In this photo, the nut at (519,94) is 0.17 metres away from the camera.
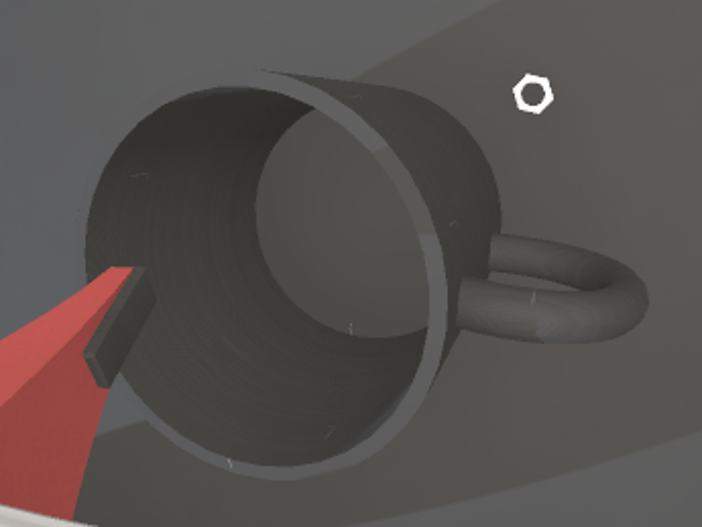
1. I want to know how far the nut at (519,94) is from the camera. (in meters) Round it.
0.17 metres
